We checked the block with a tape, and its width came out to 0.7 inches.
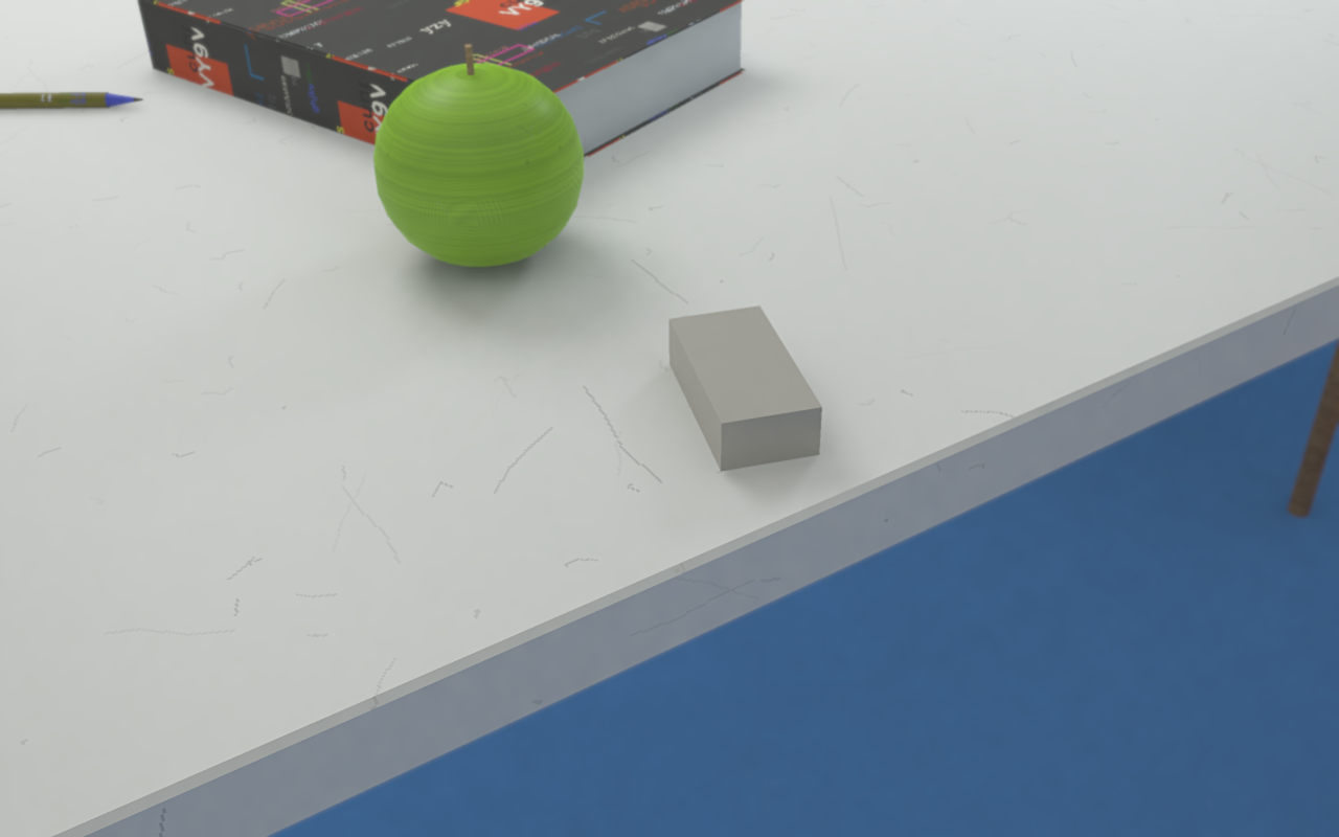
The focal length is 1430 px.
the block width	0.7 inches.
